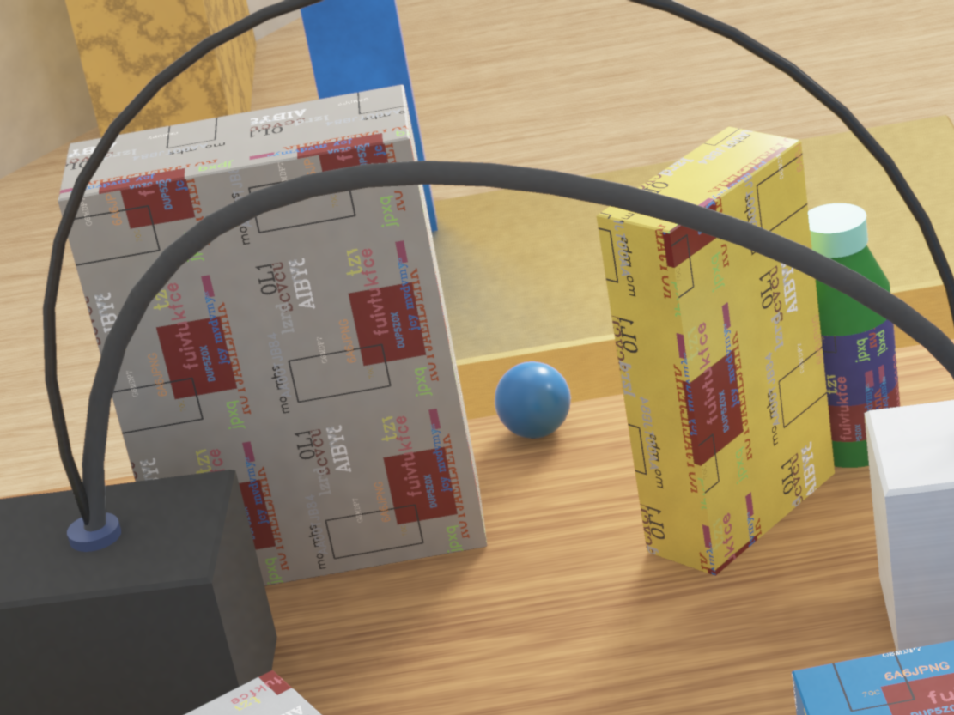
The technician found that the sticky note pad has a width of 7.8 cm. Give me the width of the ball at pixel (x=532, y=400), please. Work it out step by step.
Distance ~ 118.0 cm
Edge pixels: (495, 400), (570, 400)
Size in pixels = 570 - 495 = 75 px
Focal length ~ 2320 px
True size = distance * size in pixels / focal length = 118.0 * 75 / 2320 = 3.8 cm
